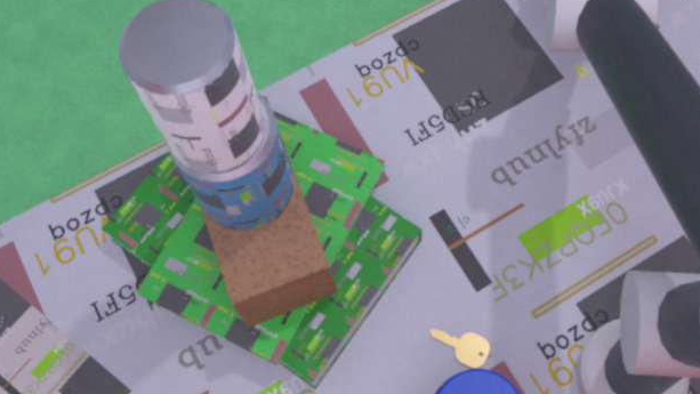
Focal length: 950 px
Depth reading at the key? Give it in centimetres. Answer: 79.9 centimetres.
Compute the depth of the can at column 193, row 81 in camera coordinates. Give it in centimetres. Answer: 52.5 centimetres.
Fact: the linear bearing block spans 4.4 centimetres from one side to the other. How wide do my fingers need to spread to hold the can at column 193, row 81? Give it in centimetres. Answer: 6.2 centimetres.
